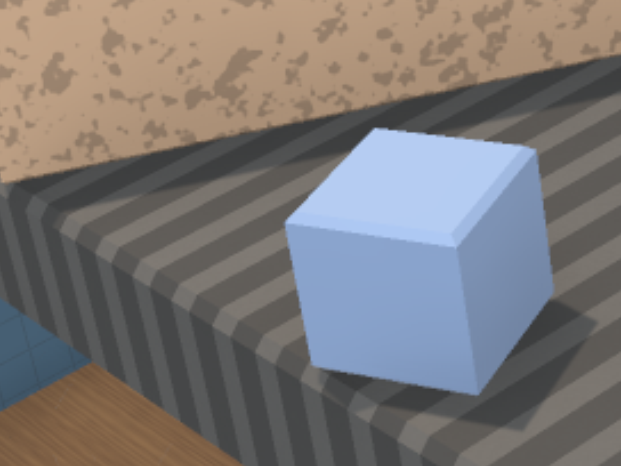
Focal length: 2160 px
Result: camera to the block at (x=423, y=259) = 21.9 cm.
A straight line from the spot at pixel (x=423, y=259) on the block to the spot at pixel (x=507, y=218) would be 1.2 cm long.
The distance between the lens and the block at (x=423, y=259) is 21.9 cm.
